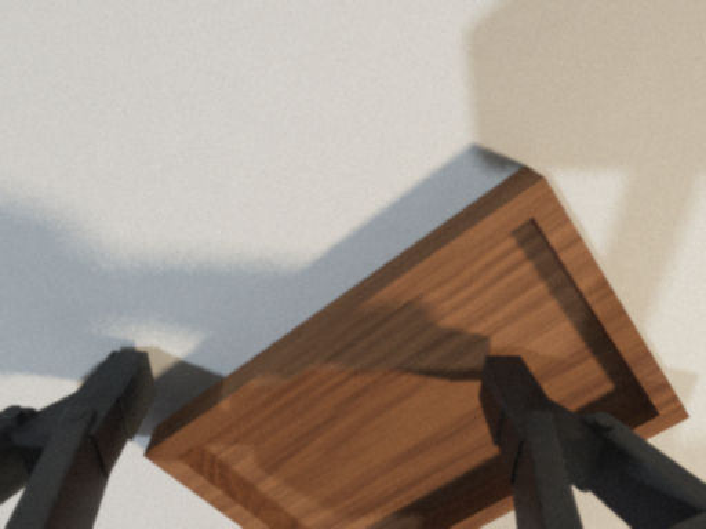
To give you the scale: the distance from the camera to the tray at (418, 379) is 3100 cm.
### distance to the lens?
It looks closer to 14.9 cm, so I'd double-check that 3100 cm.

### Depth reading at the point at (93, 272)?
About 13.1 cm.

